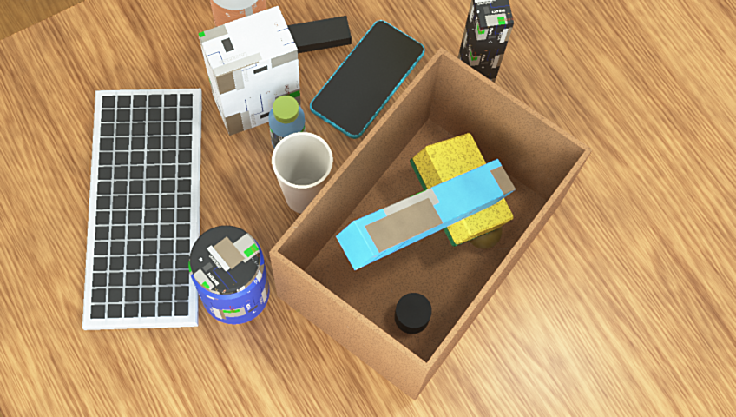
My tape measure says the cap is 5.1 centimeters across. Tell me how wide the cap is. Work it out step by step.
True size ≈ 5.1 cm (given)
Answer: 5.1 cm
